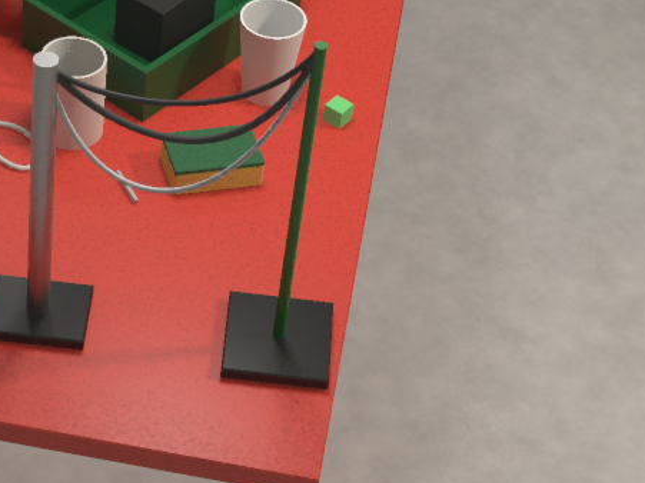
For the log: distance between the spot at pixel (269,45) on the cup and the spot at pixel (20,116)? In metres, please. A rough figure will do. 0.3
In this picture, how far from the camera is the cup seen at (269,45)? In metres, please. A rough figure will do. 2.5
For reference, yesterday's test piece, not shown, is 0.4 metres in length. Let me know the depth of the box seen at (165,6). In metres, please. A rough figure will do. 2.5
